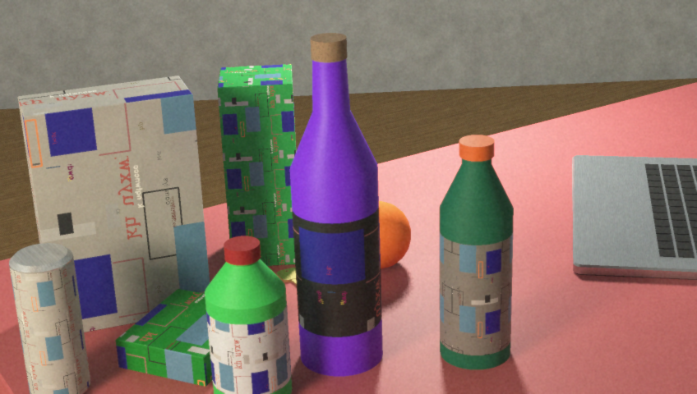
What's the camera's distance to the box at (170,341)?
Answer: 1.065 m
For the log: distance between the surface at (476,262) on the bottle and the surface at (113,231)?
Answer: 0.348 m
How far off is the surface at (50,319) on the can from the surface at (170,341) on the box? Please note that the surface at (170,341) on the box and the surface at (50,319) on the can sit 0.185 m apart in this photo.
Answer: 0.185 m
